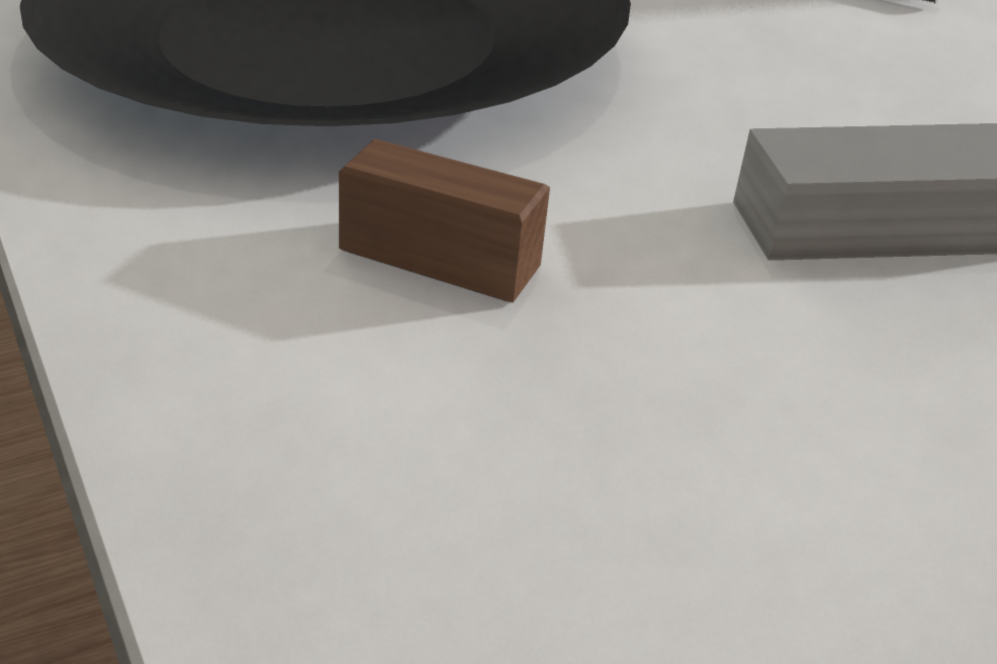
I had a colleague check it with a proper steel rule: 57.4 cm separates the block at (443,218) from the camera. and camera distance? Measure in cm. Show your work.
Distance ~ 57.4 cm (from the question)
Answer: 57.4 cm
